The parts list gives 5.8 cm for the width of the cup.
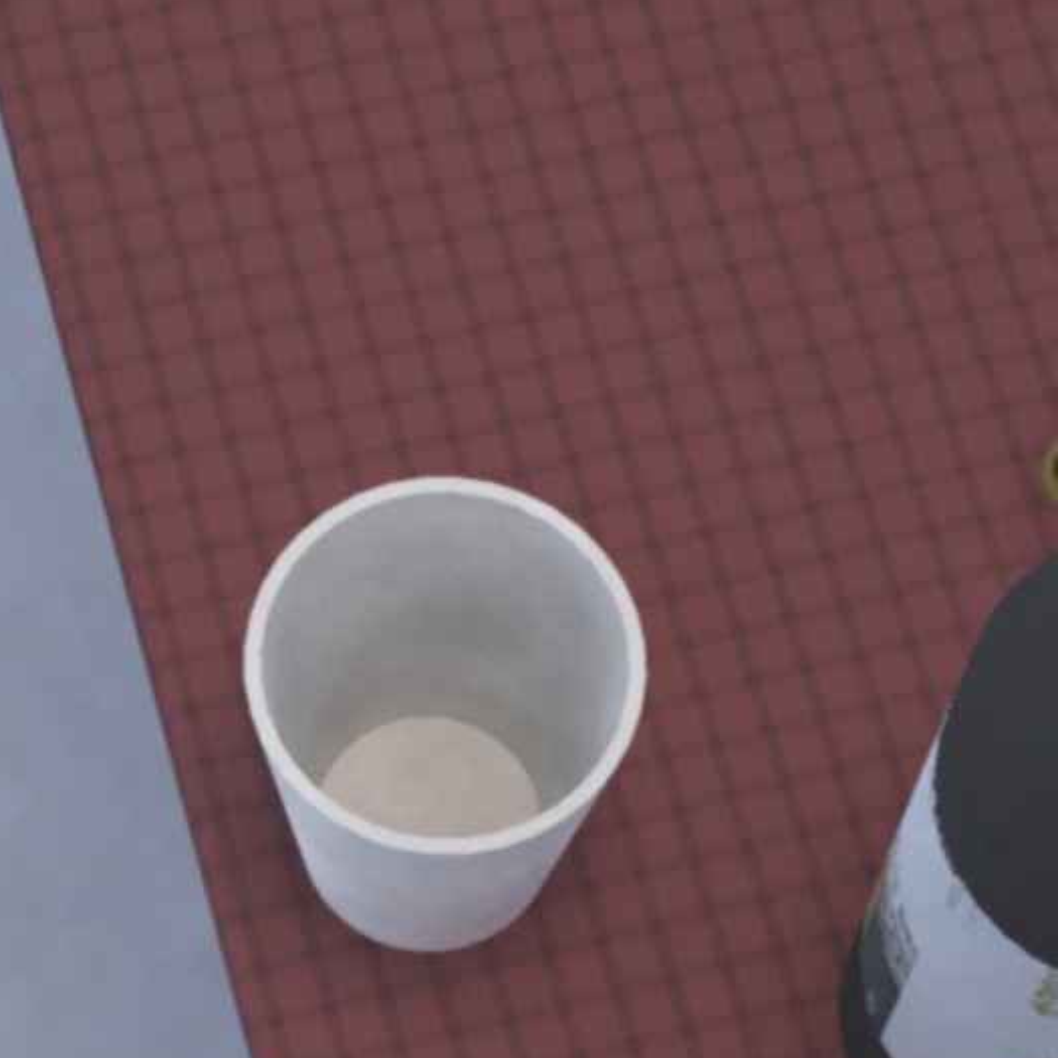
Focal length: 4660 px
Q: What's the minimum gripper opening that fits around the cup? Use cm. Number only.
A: 5.8
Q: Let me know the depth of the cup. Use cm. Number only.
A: 75.4
